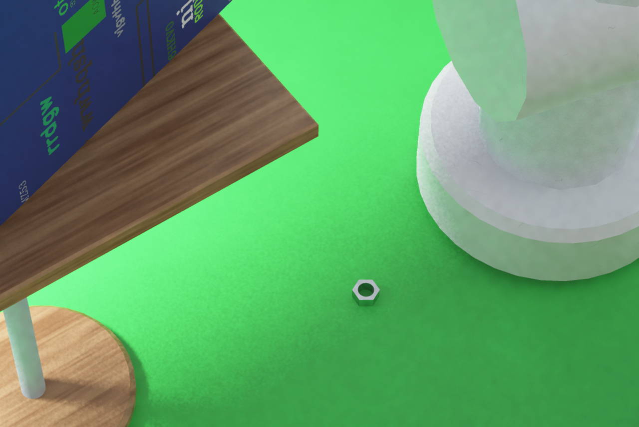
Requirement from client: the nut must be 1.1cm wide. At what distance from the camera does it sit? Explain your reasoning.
Real span: about 1.1 cm
Endpoints: (352, 293), (379, 293)
Span in pixels = 379 - 352 = 27 px
Focal length: about 1840 px
Depth = focal length * real span / span in pixels = 1840 * 1.1 / 27 = 75.0 cm
